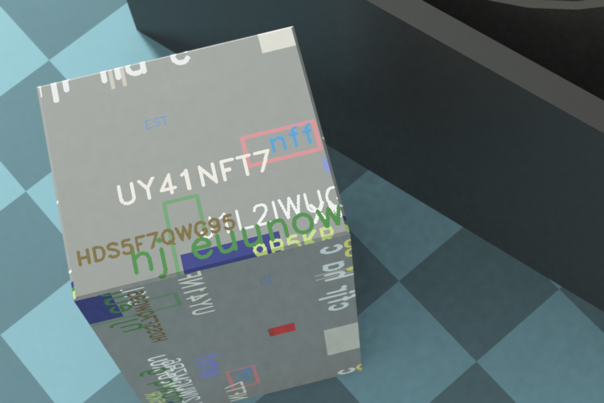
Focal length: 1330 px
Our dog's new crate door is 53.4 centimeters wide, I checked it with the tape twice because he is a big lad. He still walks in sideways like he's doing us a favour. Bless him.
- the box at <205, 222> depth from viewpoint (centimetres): 35.7
